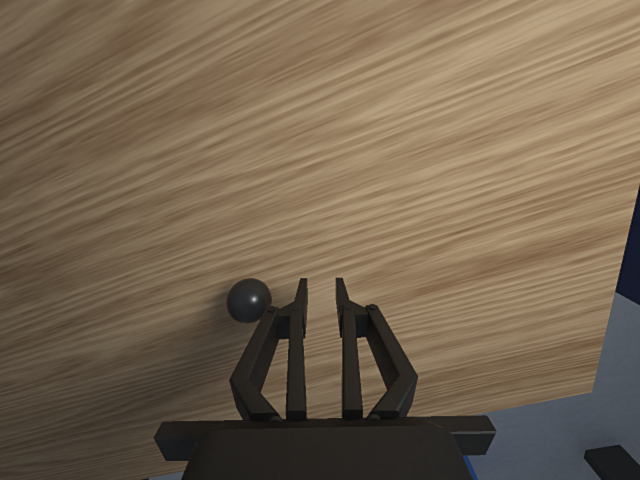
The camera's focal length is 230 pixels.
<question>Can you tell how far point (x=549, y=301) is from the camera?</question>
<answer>about 23.5 cm</answer>
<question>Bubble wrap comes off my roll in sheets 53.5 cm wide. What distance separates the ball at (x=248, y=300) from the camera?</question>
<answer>about 19 cm</answer>
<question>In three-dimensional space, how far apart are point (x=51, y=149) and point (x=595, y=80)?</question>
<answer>about 38.7 cm</answer>
